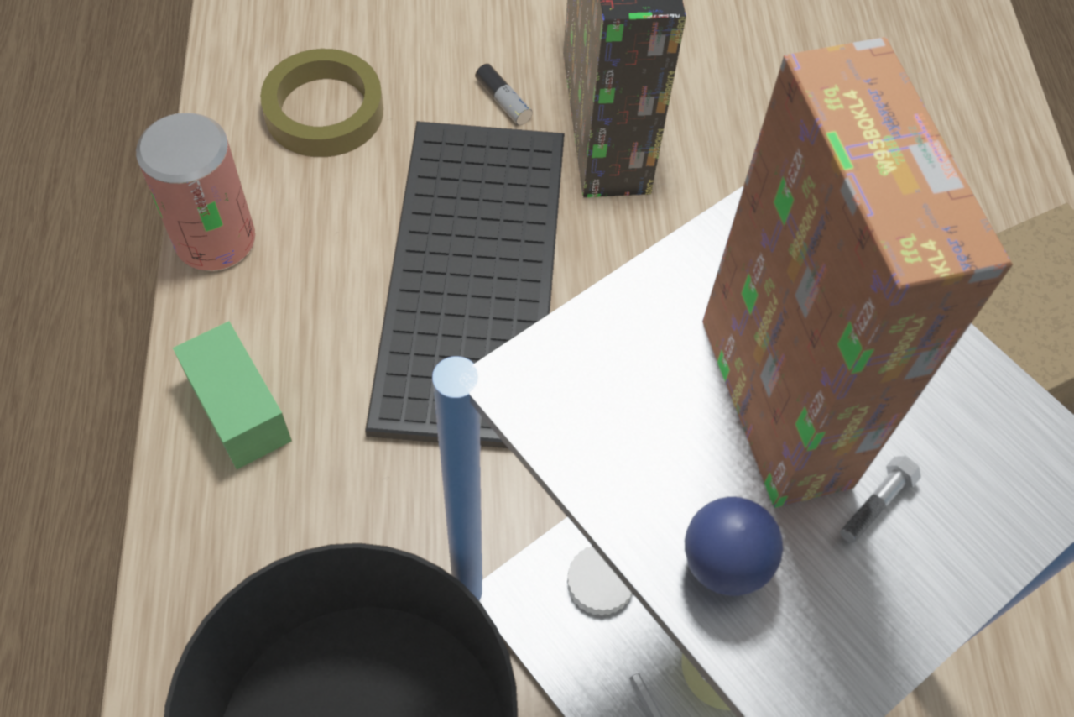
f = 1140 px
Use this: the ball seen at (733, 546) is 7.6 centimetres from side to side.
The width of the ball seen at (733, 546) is 7.6 centimetres.
